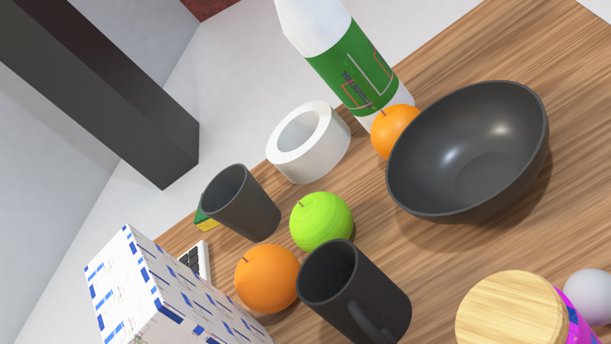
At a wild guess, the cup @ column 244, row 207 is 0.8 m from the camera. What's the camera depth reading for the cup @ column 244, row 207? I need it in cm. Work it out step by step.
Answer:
Actual size ≈ 11.1 cm
Endpoints: (210, 181), (280, 221)
Size in pixels = sqrt((280 - 210)^2 + (221 - 181)^2) = 81 px
Focal length ≈ 600 px
Distance = focal length * actual size / size in pixels = 600 * 11.1 / 81 = 82.2 cm
